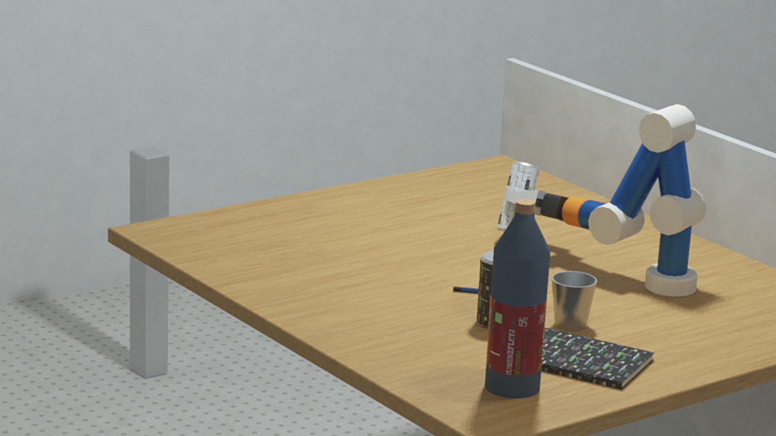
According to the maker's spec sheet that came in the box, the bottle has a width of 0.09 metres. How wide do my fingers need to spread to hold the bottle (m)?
0.09 metres.
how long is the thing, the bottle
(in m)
0.33 metres.
